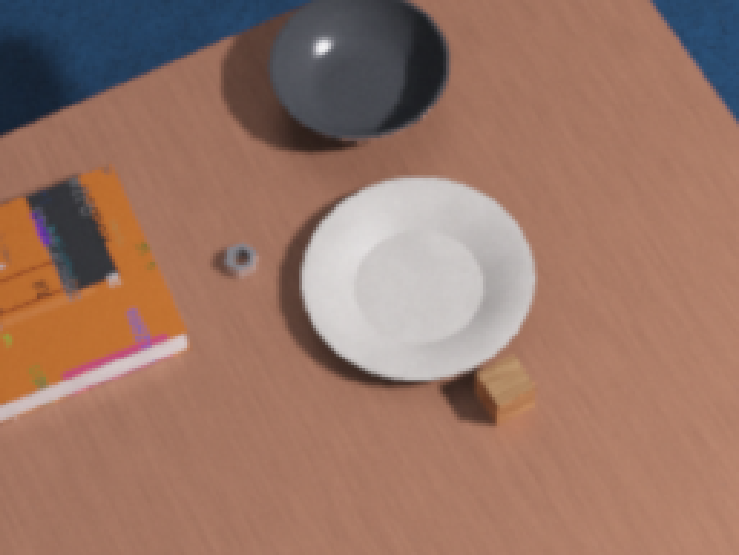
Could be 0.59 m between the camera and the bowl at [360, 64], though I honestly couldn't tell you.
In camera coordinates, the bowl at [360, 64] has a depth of 1.87 m.
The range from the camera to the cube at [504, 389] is 1.71 m.
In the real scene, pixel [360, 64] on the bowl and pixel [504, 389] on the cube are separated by 0.29 m, point to point.
